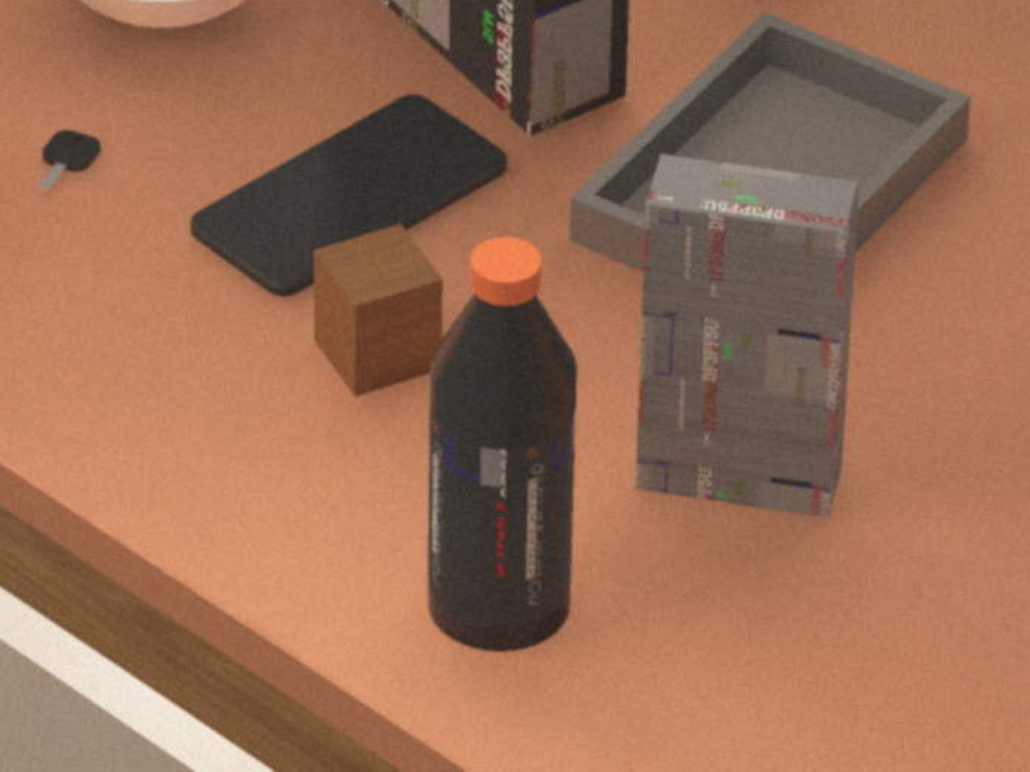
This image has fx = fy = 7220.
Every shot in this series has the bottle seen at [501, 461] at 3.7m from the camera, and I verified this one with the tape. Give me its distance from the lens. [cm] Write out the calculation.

Distance ≈ 370.0 cm, as given
No estimate is needed, so the answer is 370.0 cm.
